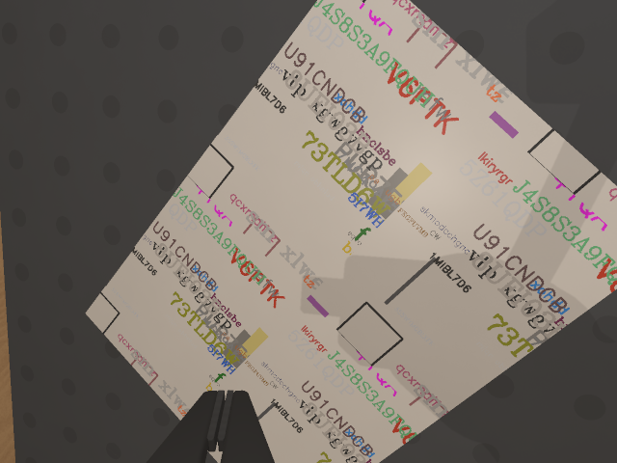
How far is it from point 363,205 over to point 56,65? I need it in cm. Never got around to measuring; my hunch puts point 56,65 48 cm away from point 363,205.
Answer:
Between point 363,205 and point 56,65, the distance is 22.9 cm.
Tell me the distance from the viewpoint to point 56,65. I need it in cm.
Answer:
The z-distance from the camera to point 56,65 is 30.4 cm.
